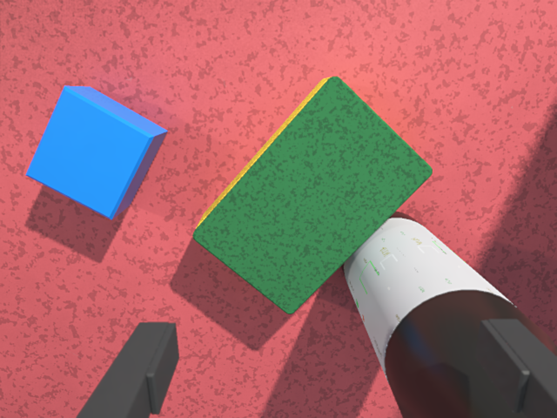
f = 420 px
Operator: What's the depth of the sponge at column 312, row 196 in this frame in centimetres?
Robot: roughly 19.4 cm
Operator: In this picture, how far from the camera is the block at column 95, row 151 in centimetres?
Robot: roughly 19.1 cm
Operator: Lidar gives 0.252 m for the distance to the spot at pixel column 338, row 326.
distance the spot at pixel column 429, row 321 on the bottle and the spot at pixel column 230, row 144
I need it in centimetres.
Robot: roughly 13.5 cm
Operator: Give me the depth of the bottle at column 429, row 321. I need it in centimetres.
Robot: roughly 13.1 cm
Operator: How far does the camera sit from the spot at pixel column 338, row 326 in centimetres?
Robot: 25.2 cm
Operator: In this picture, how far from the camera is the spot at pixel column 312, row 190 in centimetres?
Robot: roughly 19.3 cm
